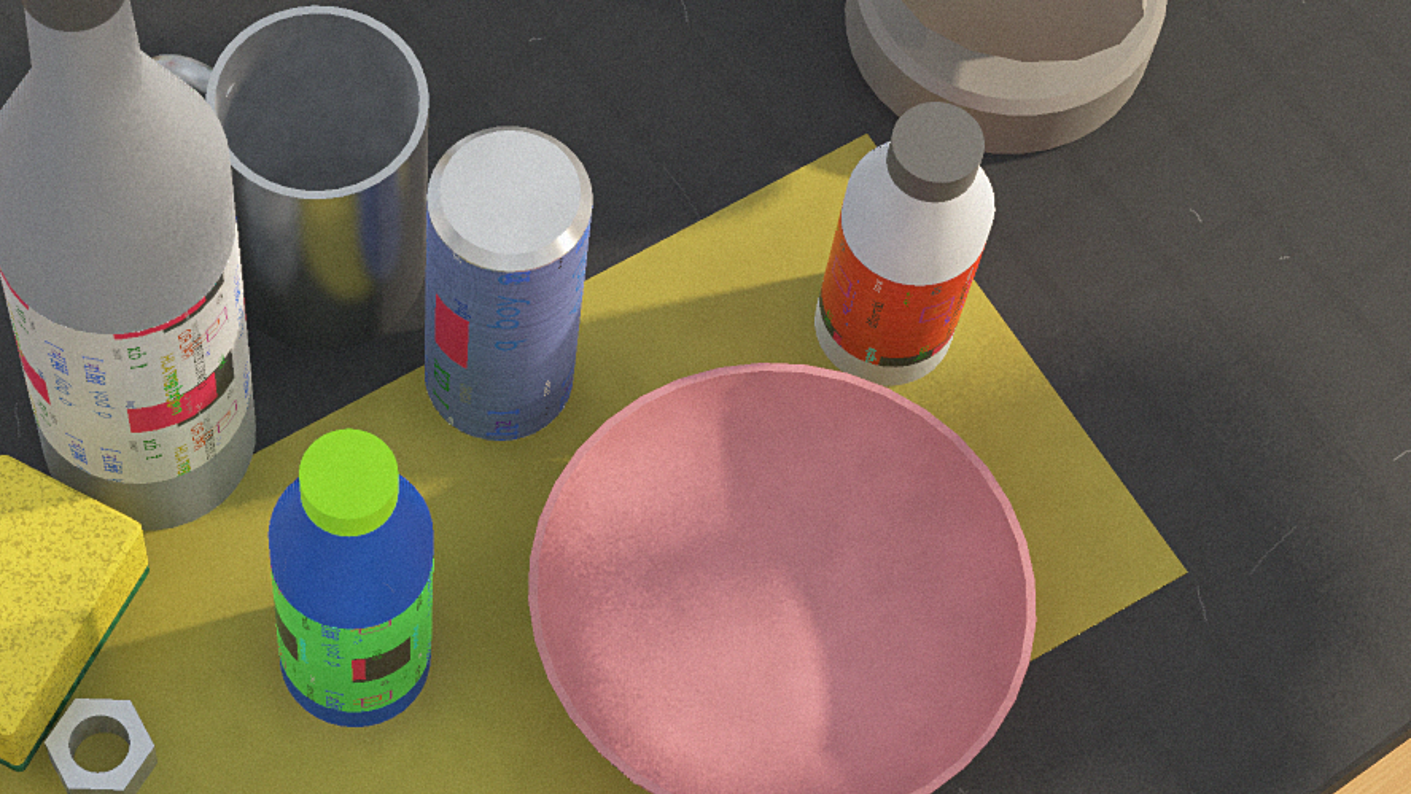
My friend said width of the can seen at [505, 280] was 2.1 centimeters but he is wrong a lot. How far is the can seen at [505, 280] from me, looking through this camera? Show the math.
Physical span: about 5.1 cm
Edges: (426, 275), (581, 292)
Apparent span = sqrt((581 - 426)^2 + (292 - 275)^2) = 156 px
Focal length: about 3220 px
Distance = focal length * physical span / apparent span = 3220 * 5.1 / 156 = 105.3 cm
